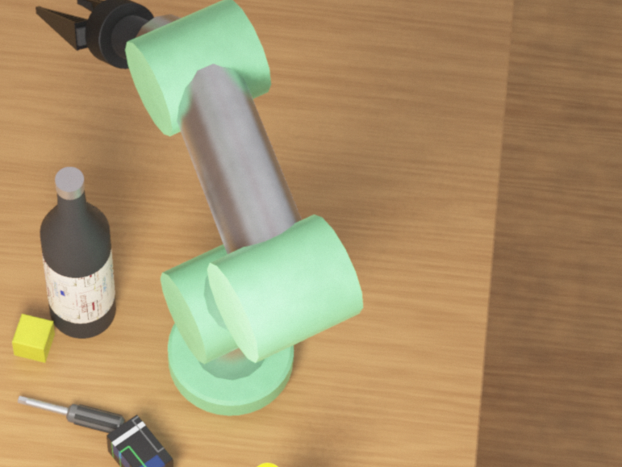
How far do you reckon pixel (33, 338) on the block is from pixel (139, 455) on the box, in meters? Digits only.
0.19
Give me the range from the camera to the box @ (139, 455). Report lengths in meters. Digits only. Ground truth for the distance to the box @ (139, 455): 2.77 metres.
2.77
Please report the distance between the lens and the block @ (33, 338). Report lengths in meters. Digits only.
2.84
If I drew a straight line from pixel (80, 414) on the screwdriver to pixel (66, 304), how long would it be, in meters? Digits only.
0.12
